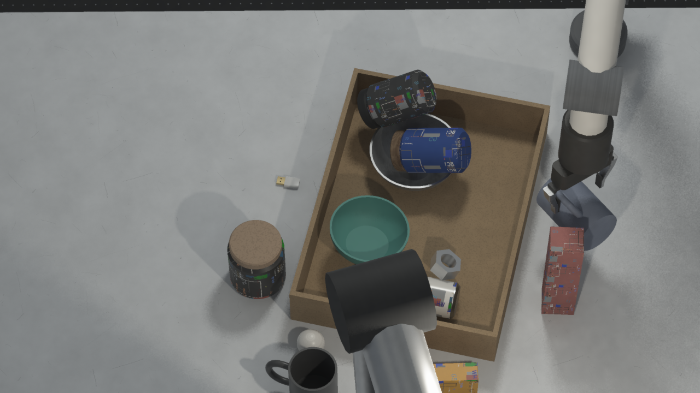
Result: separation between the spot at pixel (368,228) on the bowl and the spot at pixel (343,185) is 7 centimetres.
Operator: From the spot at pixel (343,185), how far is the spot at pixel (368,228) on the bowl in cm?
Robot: 7 centimetres
